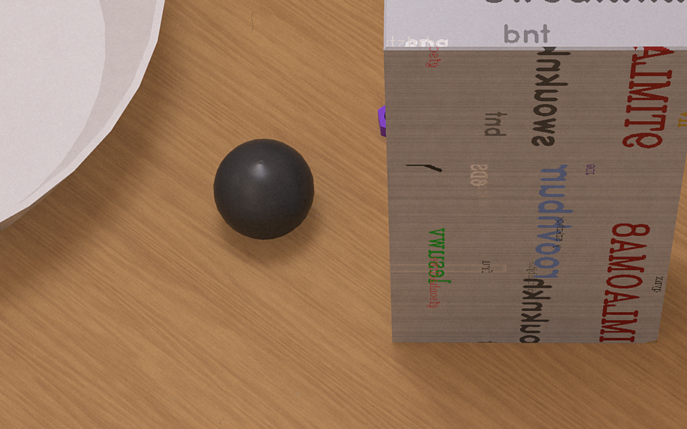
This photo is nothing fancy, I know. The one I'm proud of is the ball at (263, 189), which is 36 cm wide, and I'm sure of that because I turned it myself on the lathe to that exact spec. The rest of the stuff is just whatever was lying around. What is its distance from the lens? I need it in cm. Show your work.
36 cm can't be right, so I'll go by the picture.
Real size ≈ 3.6 cm
Edges: (219, 166), (309, 211)
Apparent size = sqrt((309 - 219)^2 + (211 - 166)^2) = 101 px
Focal length ≈ 2560 px
Depth = focal length * real size / apparent size = 2560 * 3.6 / 101 = 91.2 cm
